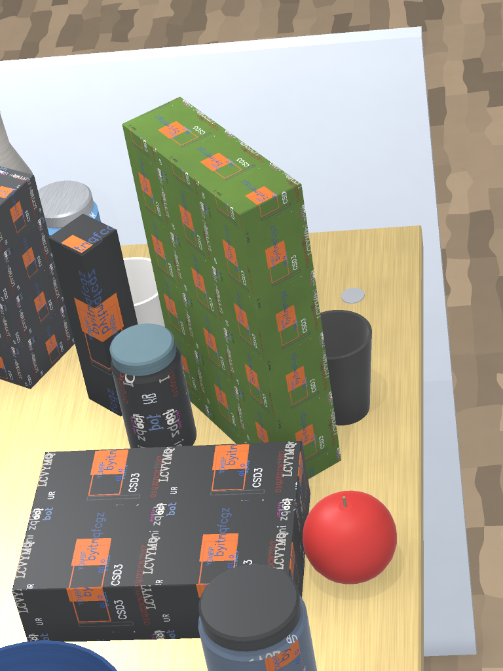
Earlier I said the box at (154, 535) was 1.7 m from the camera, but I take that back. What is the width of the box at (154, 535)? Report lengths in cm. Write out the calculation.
Depth ≈ 150.0 cm
Opposite edges: (22, 549), (302, 537)
Size in pixels = √((302 − 22)² + (549 − 537)²) = 280 px
Focal length ≈ 1870 px
Real size = depth × size in pixels / focal length = 150.0 × 280 / 1870 = 22.5 cm
